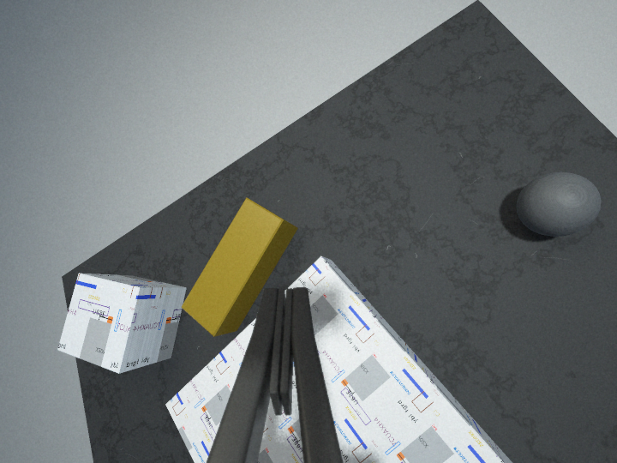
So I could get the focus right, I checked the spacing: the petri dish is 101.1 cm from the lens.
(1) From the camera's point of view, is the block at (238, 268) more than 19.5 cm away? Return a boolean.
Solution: True
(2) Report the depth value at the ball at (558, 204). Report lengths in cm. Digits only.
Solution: 17.5
